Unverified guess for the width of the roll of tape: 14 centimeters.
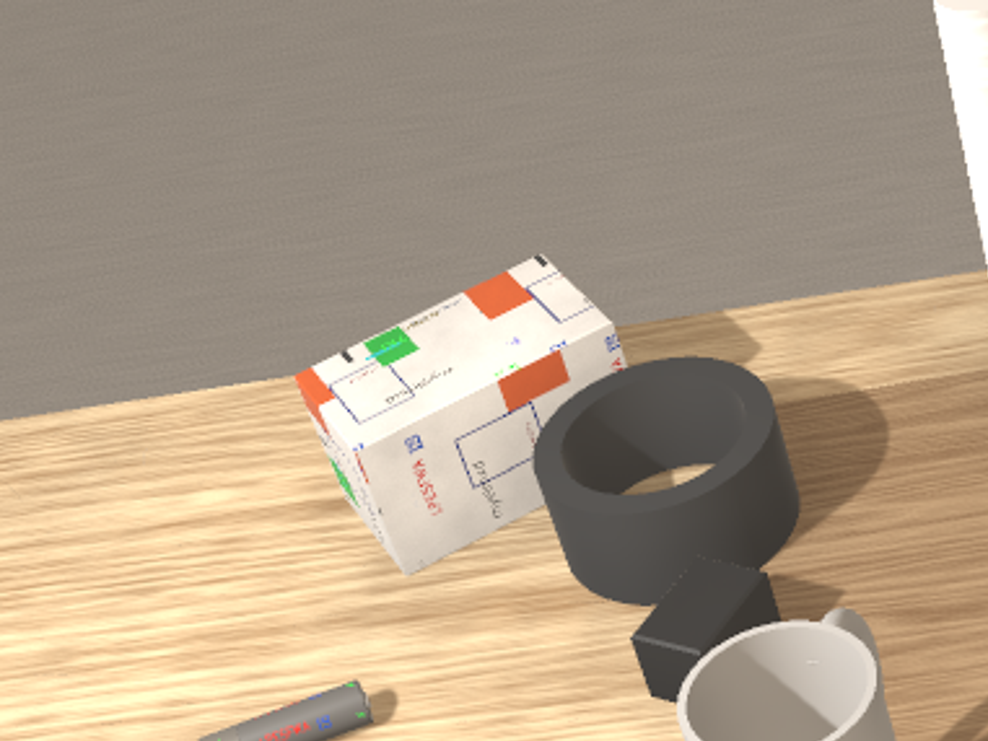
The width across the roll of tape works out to 9.7 centimeters.
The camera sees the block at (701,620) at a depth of 98.2 centimeters.
